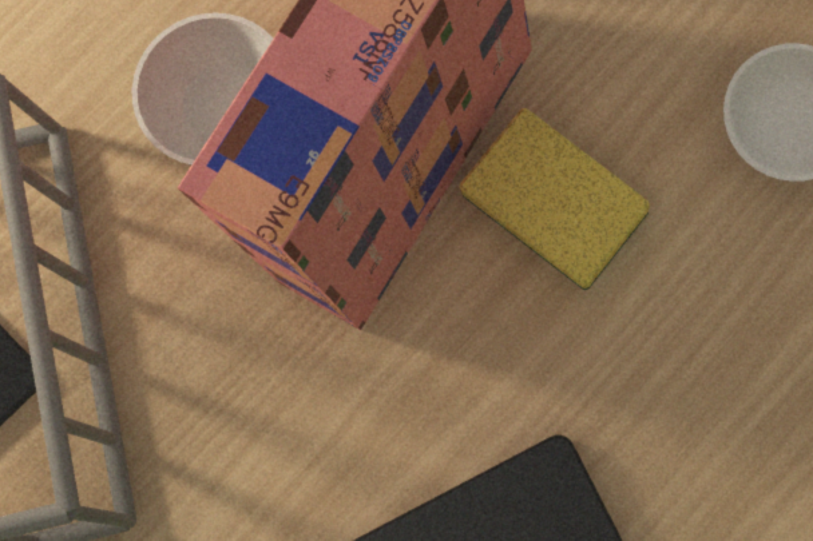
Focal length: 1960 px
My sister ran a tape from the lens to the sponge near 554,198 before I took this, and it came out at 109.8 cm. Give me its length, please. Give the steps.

Depth = 109.8 cm (as stated)
Endpoints: (489, 147), (619, 248)
Size in pixels = √((619 − 489)² + (248 − 147)²) = 165 px
True size = depth × size in pixels ÷ focal length = 109.8 × 165 ÷ 1960 = 9.2 cm
